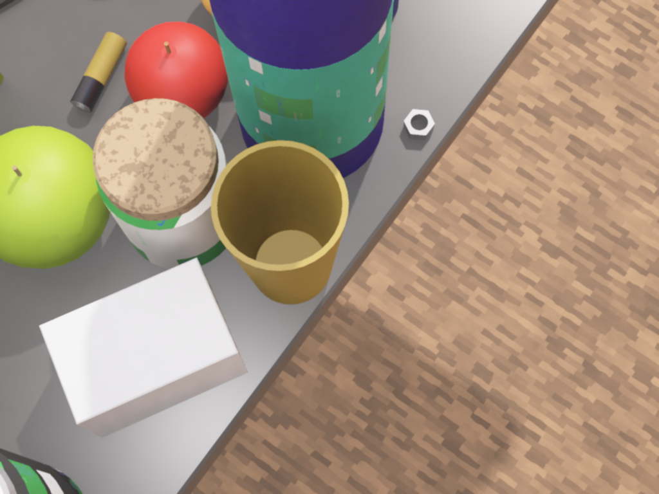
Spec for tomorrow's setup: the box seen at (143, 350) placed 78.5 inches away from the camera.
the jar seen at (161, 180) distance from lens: 21.2 inches
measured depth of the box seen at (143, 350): 21.9 inches
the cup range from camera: 24.2 inches
